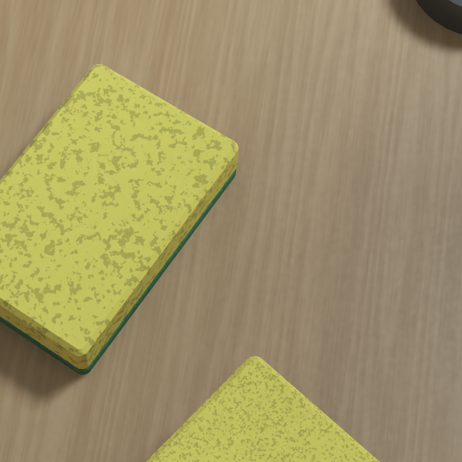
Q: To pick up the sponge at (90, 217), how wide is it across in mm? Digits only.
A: 74
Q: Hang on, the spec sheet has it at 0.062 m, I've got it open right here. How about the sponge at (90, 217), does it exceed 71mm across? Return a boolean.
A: false
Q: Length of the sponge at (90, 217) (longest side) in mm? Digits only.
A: 93
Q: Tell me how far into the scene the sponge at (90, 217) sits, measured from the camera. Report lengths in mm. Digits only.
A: 451
